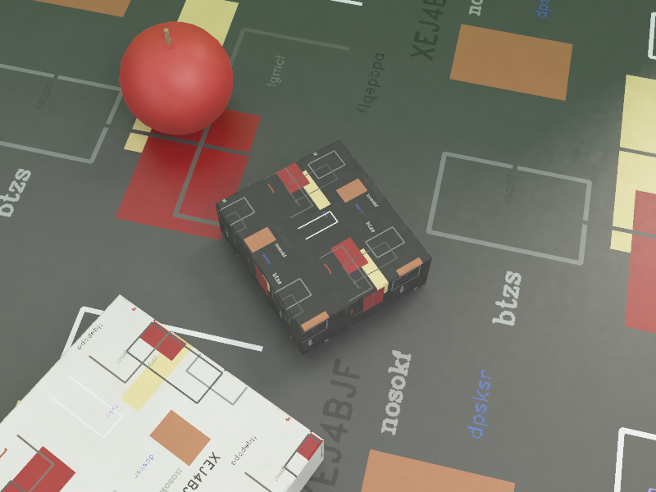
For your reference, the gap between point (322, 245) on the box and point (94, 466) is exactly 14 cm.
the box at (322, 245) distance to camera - 41.2 cm.
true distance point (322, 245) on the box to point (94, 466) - 14 cm.
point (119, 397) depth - 37.2 cm.
